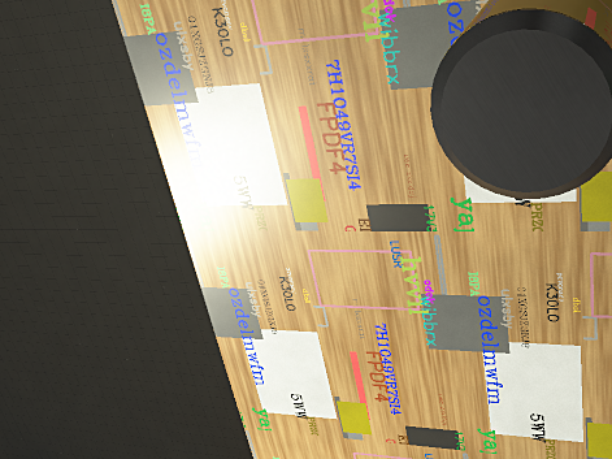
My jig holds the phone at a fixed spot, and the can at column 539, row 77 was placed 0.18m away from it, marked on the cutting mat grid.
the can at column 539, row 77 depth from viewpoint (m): 0.18
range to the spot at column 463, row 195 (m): 0.351
